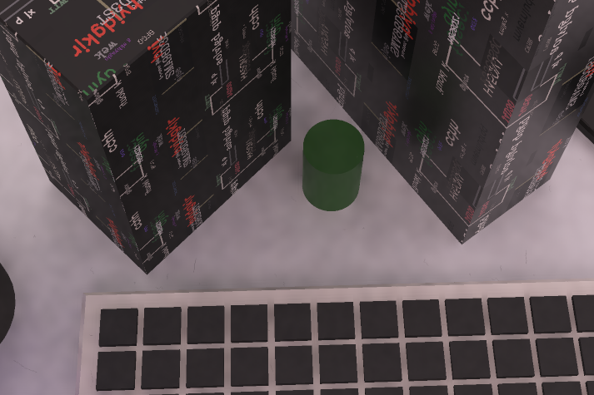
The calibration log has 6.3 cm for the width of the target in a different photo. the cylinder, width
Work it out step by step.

Depth ≈ 47.4 cm
Edge pixels: (302, 164), (361, 166)
Apparent size = √((361 − 302)² + (166 − 164)²) = 59 px
Focal length ≈ 1050 px
Physical size = depth × apparent size ÷ focal length = 47.4 × 59 ÷ 1050 = 2.7 cm
